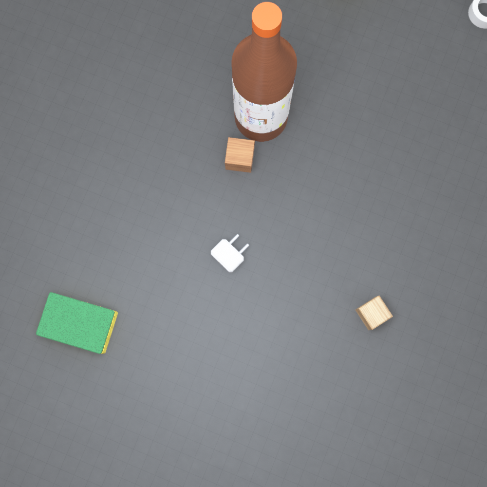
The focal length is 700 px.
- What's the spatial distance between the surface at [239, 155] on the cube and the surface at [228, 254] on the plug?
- 13.5 cm.
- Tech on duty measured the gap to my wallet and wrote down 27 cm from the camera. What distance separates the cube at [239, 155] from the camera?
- 94.6 cm.
